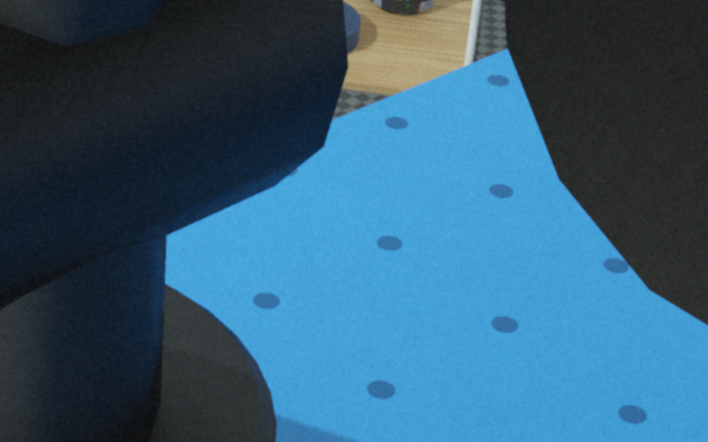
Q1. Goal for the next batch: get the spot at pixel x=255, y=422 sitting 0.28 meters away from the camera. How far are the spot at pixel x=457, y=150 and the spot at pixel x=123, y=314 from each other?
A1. The distance is about 0.229 meters.

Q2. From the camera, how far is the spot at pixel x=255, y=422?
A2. 0.433 meters, roughly.

